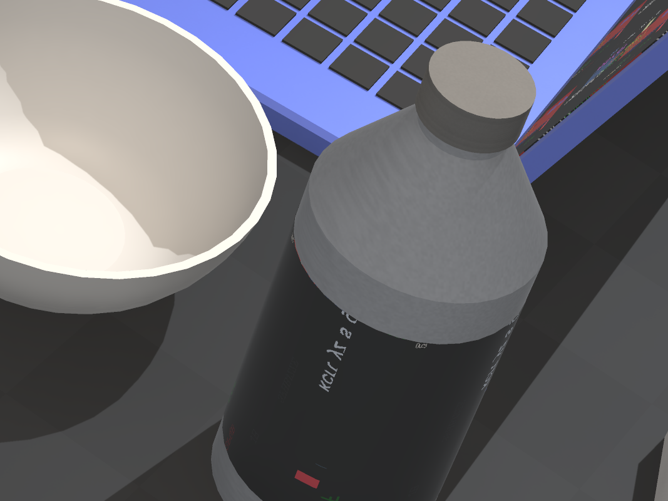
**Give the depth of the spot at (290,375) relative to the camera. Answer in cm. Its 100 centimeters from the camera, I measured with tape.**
100 centimeters.

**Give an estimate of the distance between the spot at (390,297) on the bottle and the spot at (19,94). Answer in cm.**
24.7 centimeters.

